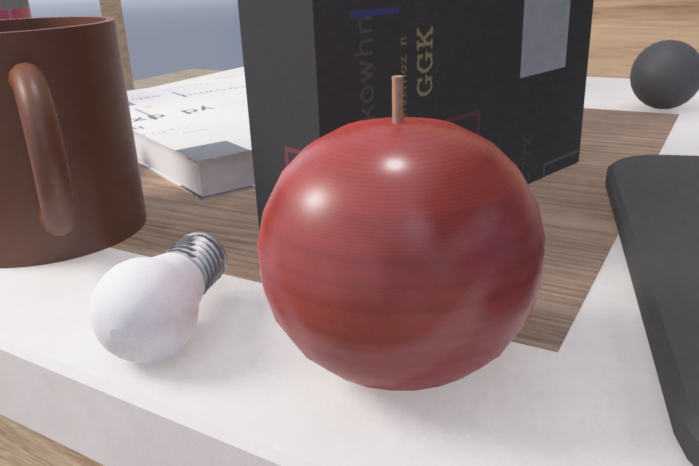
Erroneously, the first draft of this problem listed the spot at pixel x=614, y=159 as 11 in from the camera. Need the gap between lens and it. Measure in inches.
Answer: 13.1 in.
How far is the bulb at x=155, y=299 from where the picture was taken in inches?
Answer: 6.5 in.
